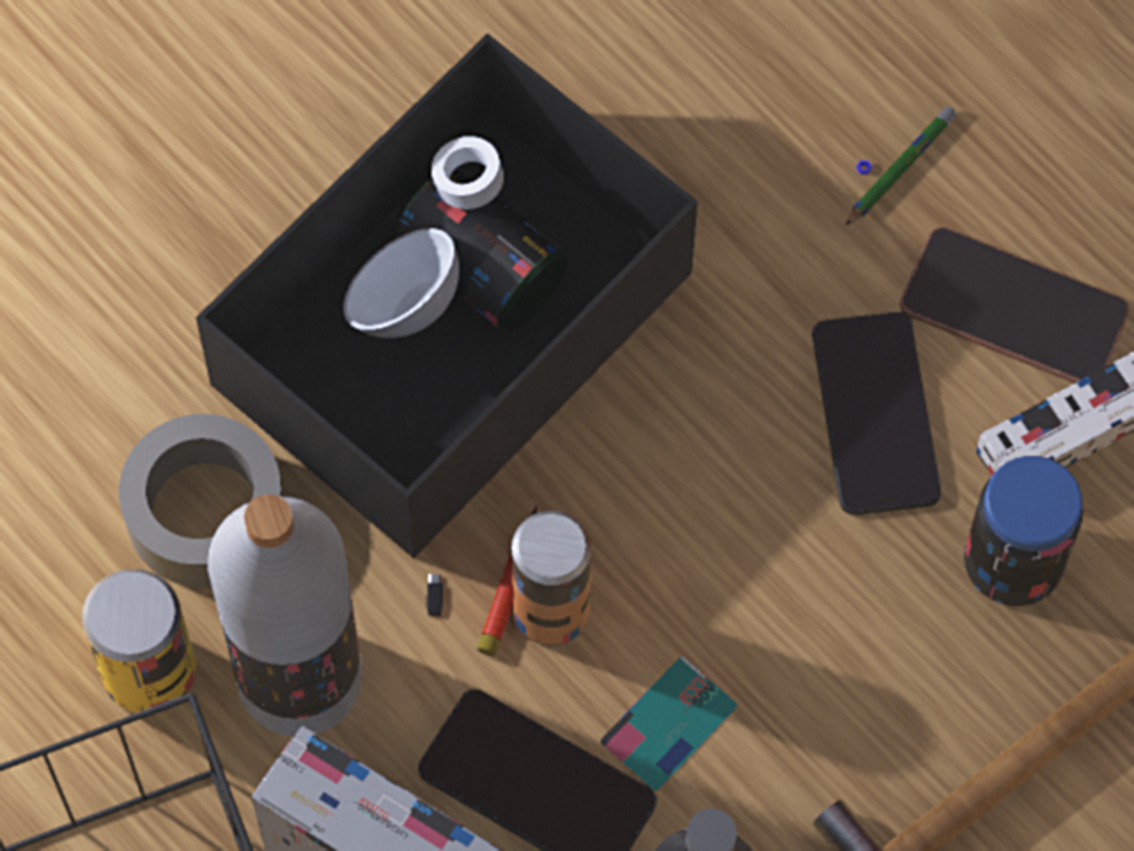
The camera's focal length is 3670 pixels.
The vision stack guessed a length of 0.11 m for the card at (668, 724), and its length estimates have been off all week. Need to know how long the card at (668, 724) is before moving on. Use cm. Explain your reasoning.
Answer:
Depth ≈ 255.3 cm
Opposite edges: (627, 766), (709, 680)
Size in the image = √((709 − 627)² + (766 − 680)²) = 119 px
Physical size = depth × size in the image / focal length = 255.3 × 119 / 3670 = 8.3 cm
